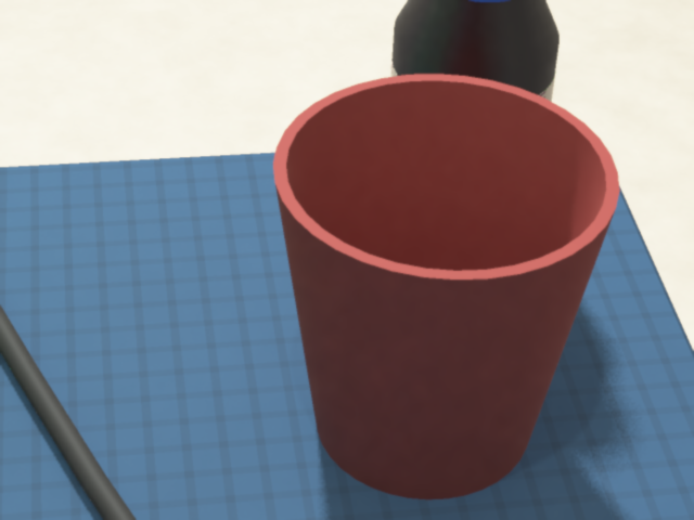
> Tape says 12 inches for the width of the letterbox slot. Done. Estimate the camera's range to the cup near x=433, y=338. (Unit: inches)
14.7 inches
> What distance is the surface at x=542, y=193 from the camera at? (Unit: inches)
16.5 inches
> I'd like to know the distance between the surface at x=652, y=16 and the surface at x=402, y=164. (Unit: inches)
73.6 inches
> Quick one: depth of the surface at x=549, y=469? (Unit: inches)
16.9 inches
